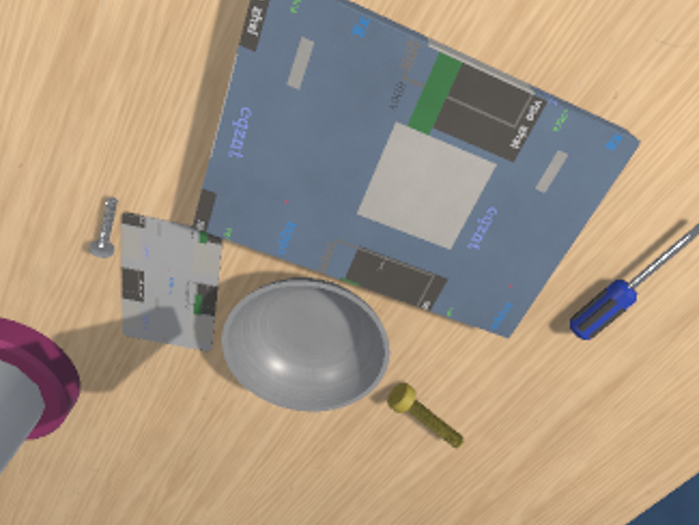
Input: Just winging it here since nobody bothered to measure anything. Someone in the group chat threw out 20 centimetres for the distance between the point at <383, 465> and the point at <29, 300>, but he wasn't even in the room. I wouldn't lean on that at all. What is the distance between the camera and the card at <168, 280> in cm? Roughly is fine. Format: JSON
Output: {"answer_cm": 33}
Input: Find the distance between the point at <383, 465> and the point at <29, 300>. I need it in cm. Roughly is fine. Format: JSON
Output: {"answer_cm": 25}
